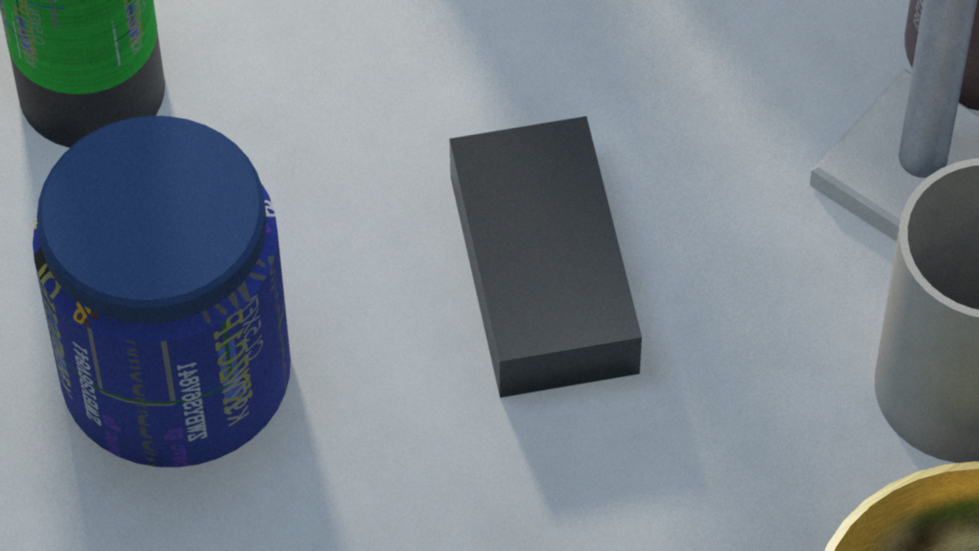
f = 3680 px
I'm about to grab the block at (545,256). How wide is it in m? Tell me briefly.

About 0.06 m.

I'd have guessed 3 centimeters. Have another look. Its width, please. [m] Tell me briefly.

Around 0.06 m, I'd say.

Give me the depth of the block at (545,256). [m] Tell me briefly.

1.43 m from the camera.

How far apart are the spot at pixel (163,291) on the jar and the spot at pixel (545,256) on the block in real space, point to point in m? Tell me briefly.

approx 0.18 m

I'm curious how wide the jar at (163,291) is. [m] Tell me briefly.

About 0.09 m across.

